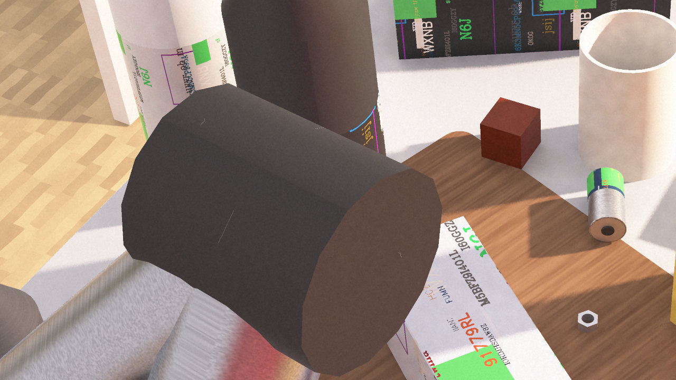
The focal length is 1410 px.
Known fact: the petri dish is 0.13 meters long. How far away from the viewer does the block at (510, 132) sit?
1.03 meters

